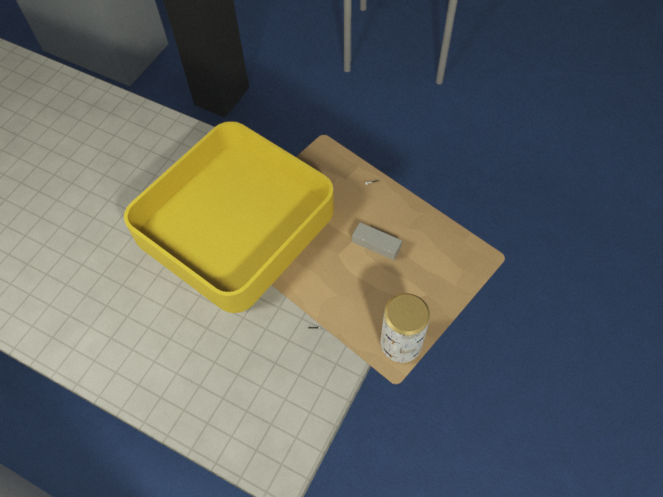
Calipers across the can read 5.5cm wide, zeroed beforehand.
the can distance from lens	79.3cm.
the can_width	5.5cm.
